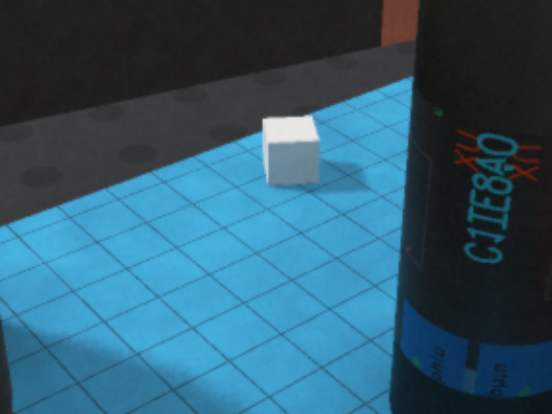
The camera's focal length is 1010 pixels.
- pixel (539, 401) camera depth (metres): 0.37
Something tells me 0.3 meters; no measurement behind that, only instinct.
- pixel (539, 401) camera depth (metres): 0.37
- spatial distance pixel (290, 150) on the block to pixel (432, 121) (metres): 0.23
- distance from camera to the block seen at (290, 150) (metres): 0.55
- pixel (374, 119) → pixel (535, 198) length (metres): 0.32
